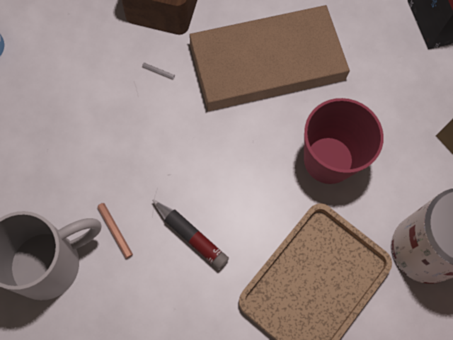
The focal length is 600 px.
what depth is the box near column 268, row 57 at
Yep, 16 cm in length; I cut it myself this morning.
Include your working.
True size = 16.0 cm, as given
Opposite edges: (197, 72), (338, 41)
Apparent size = √((338 − 197)² + (72 − 41)²) = 144 px
Distance = focal length × true size ÷ apparent size = 600 × 16.0 ÷ 144 = 66.7 cm
